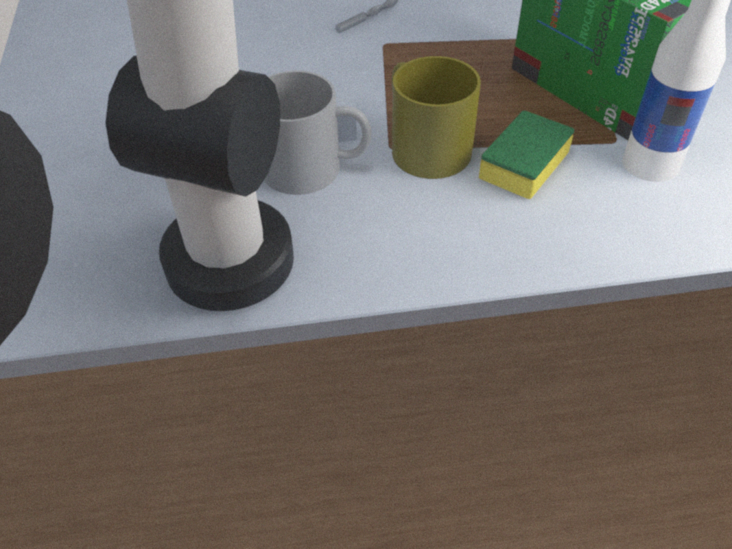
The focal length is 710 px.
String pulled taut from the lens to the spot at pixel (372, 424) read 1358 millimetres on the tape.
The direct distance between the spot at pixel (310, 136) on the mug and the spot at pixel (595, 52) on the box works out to 312 millimetres.
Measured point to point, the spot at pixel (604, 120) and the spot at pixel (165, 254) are 479 millimetres apart.
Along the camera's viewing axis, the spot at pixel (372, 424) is 1358 millimetres out.
